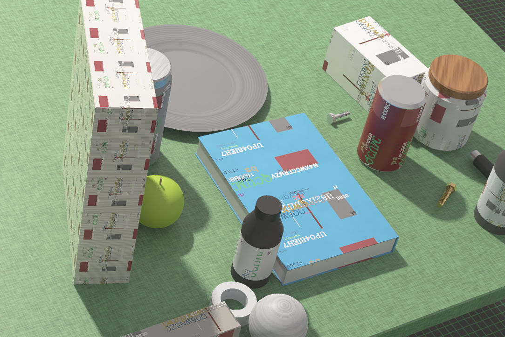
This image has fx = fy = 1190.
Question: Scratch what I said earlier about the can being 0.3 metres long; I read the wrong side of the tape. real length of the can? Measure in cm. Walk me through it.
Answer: Depth: about 156.9 cm
Endpoints: (376, 170), (407, 76)
Size in the image = sqrt((407 - 376)^2 + (170 - 76)^2) = 99 px
True size = depth * size in the image / focal length = 156.9 * 99 / 1190 = 13.1 cm
